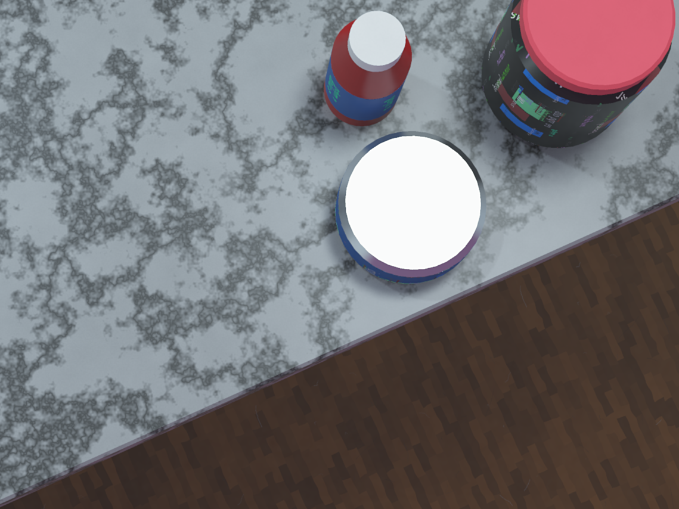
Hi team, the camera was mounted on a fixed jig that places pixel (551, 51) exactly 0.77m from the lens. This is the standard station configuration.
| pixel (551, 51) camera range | 0.77m |
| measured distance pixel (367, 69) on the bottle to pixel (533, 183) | 0.13m |
